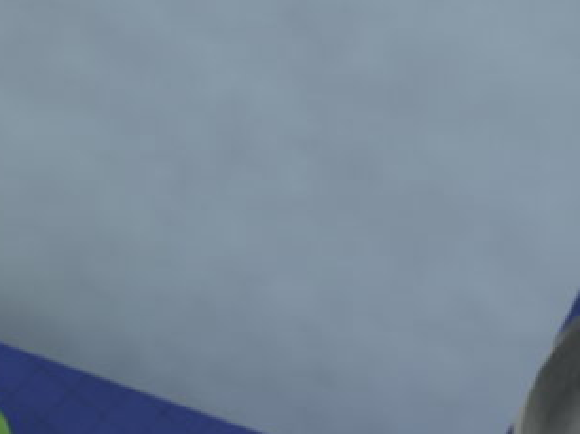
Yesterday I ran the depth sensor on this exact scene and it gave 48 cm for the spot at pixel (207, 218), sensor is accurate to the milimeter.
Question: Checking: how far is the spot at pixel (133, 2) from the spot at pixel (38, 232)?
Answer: around 14.8 cm

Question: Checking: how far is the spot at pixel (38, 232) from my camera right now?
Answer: around 52.6 cm

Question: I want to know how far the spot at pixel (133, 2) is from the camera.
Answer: around 40.1 cm

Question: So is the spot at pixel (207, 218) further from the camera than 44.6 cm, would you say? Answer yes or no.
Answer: yes

